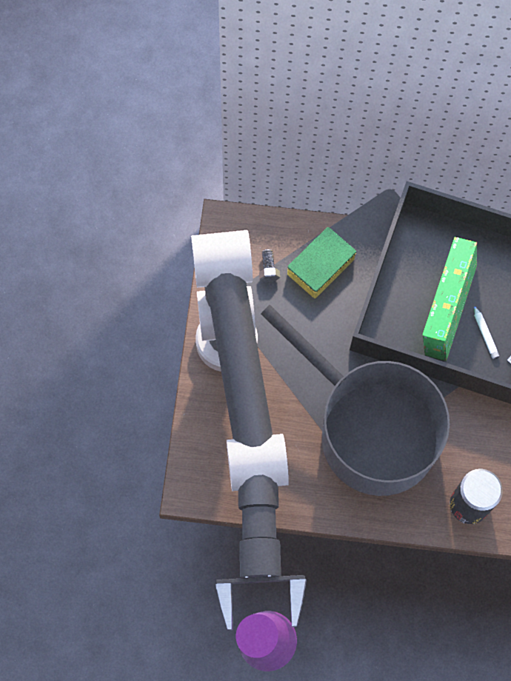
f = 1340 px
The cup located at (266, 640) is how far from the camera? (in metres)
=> 1.92 m
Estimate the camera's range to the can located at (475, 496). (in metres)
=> 2.09 m
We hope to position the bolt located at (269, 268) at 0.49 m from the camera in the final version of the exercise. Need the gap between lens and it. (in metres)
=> 2.3 m
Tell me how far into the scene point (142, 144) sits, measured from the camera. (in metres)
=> 3.23 m
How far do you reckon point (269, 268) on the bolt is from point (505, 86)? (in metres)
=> 0.6 m
